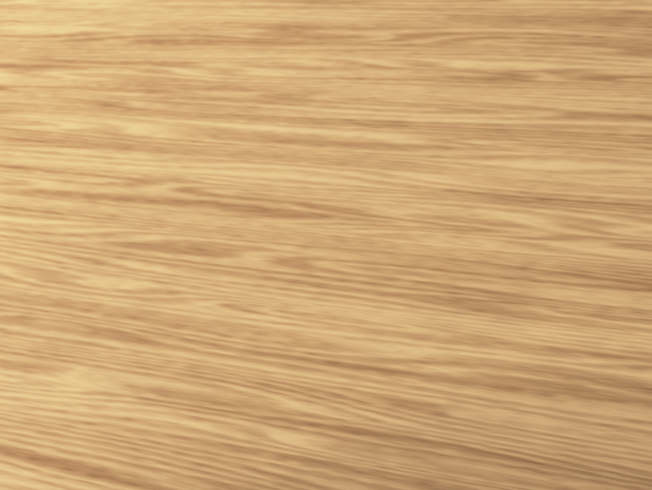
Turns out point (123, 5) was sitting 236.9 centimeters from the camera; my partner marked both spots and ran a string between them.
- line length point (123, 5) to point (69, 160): 39.6 centimeters
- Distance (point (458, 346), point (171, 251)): 31.8 centimeters
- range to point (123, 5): 236.9 centimeters
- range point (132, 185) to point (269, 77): 19.1 centimeters
